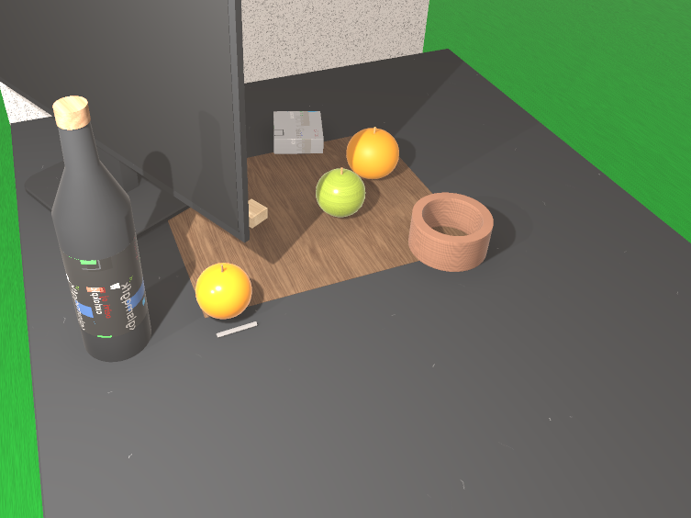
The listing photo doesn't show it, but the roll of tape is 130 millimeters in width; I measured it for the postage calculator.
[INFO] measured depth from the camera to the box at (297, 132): 1481 millimeters
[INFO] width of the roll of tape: 130 millimeters
